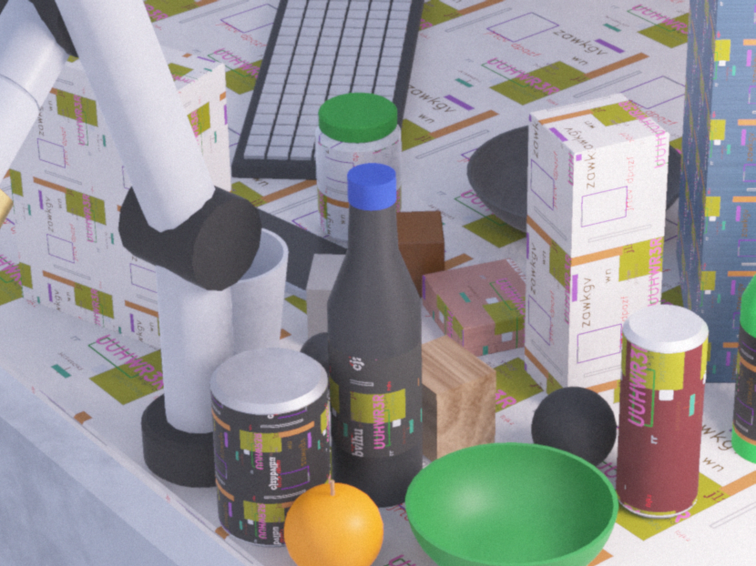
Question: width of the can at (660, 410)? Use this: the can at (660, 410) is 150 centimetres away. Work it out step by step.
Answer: Distance = 150.0 cm (your figure)
Endpoints: (619, 409), (702, 413)
Apparent size = sqrt((702 - 619)^2 + (413 - 409)^2) = 83 px
Focal length: about 2520 px
Real size = distance * apparent size / focal length = 150.0 * 83 / 2520 = 4.9 cm
